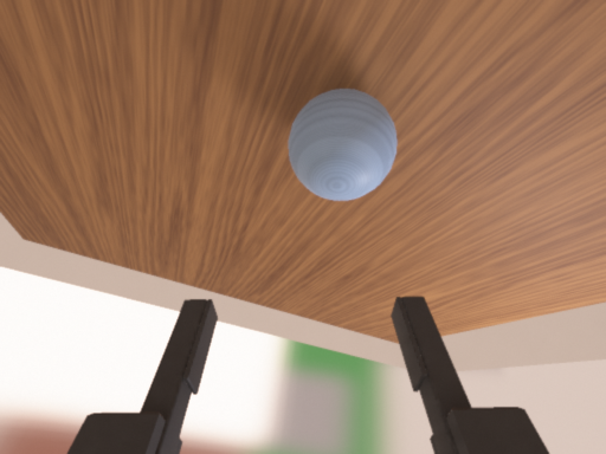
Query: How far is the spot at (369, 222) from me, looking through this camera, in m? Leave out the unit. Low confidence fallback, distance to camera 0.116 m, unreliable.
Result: 0.27
